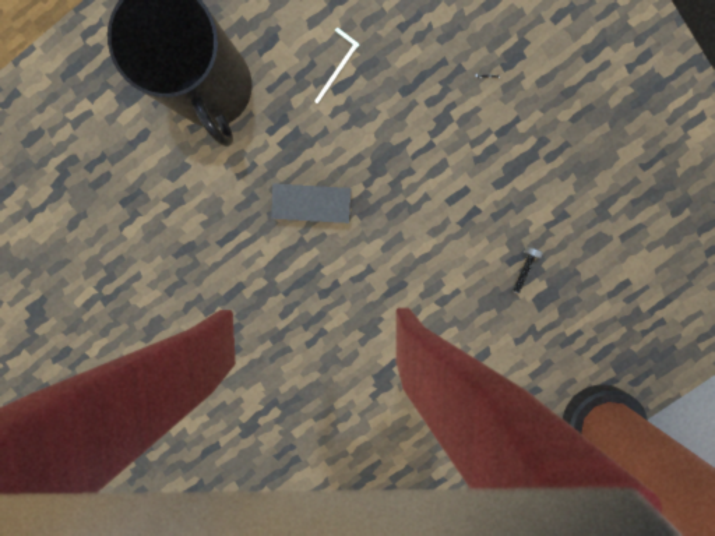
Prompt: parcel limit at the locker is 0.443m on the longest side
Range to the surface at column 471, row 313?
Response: 0.466m

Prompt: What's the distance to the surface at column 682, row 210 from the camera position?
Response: 0.452m

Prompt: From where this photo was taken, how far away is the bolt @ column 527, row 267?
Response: 0.446m

